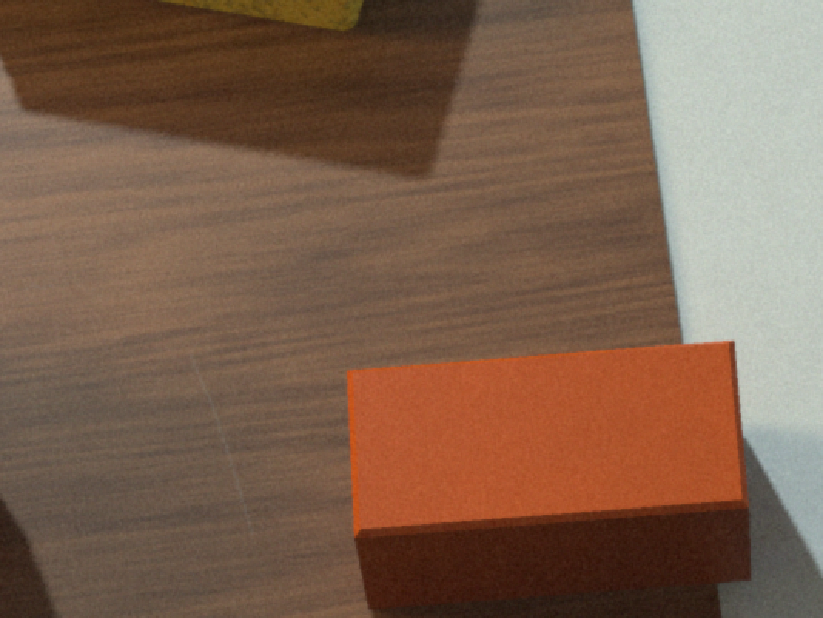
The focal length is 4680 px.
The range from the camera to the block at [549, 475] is 0.904 m.
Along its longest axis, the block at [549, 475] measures 0.075 m.
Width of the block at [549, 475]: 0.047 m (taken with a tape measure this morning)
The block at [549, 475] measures 0.047 m across.
